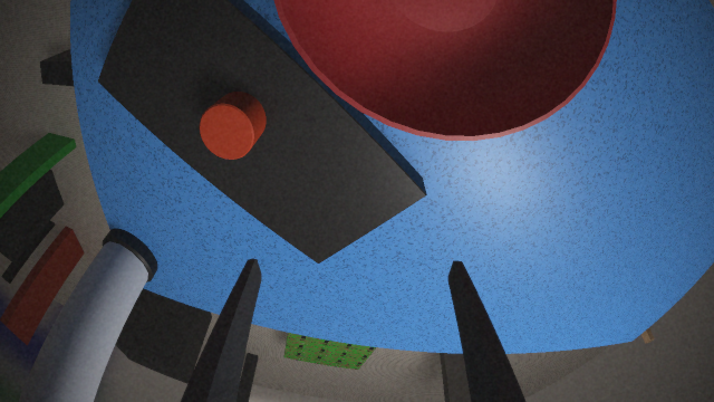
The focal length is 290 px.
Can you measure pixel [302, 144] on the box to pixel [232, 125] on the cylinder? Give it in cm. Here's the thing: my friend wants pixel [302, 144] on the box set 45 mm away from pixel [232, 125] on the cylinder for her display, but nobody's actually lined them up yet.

Roughly 5.2 cm

